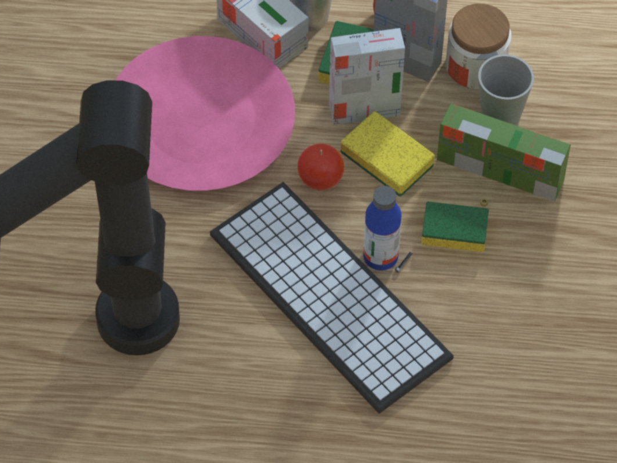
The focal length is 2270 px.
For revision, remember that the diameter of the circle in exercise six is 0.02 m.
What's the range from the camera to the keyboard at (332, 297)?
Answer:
The distance from the camera to the keyboard at (332, 297) is 3.05 m.
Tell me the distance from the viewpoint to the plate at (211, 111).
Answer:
The distance from the camera to the plate at (211, 111) is 3.23 m.
